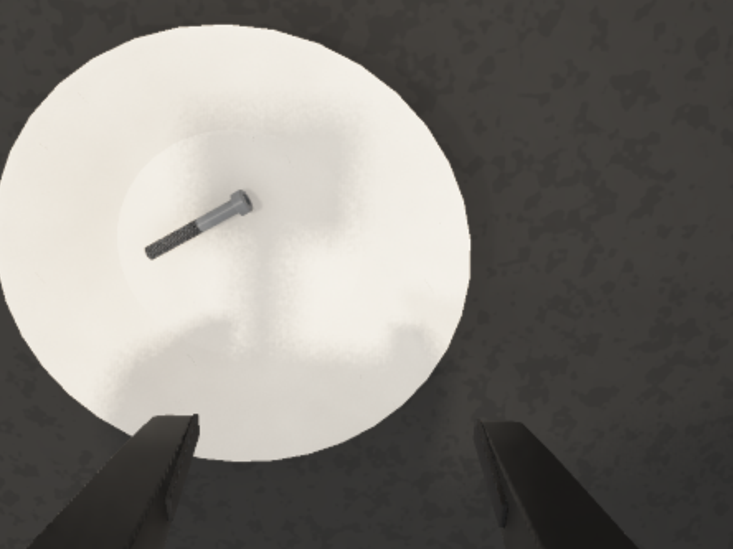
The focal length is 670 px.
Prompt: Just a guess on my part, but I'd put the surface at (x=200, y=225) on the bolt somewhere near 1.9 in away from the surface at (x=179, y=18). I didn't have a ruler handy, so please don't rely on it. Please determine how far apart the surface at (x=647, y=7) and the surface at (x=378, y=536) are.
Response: 8.3 in

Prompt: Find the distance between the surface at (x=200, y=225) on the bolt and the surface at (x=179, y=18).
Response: 2.4 in

